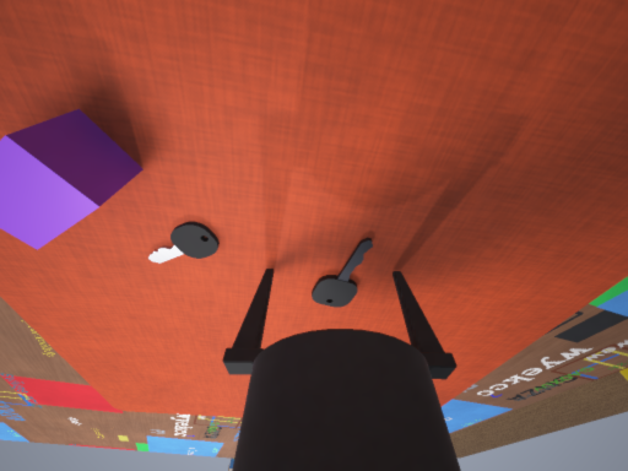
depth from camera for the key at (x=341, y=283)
I'd say 14.9cm.
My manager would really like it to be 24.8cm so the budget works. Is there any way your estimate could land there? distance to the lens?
The camera is 14.9cm from the key at (x=341, y=283).
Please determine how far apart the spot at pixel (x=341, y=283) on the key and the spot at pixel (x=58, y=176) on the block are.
Looks like 12.7cm.
